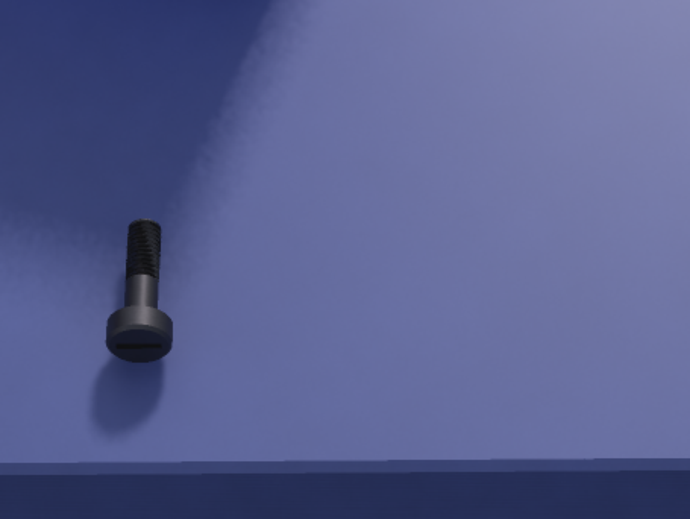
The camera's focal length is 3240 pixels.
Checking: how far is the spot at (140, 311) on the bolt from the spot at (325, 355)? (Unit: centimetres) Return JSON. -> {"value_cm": 4.4}
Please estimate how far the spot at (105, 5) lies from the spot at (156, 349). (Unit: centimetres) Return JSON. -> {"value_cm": 11}
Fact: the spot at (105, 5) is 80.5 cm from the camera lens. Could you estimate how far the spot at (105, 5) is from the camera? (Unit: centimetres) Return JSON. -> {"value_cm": 80.5}
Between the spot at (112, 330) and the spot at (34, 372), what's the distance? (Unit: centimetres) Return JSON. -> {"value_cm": 2.3}
